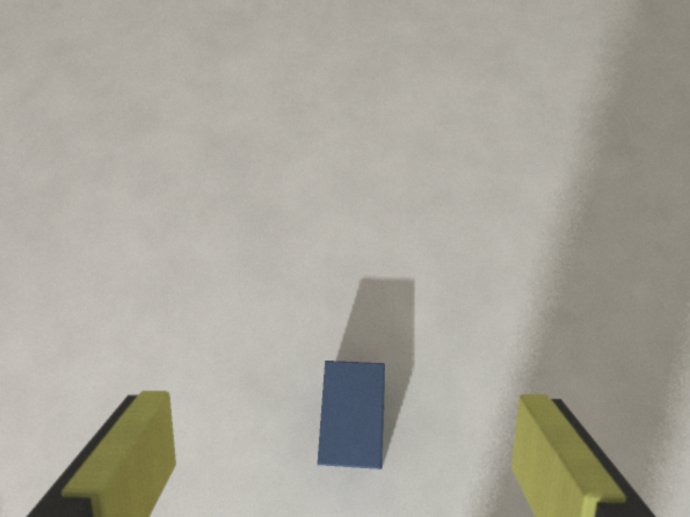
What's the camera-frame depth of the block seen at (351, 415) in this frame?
Around 36.3 cm.
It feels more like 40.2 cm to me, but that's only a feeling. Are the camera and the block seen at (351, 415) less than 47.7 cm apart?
Yes
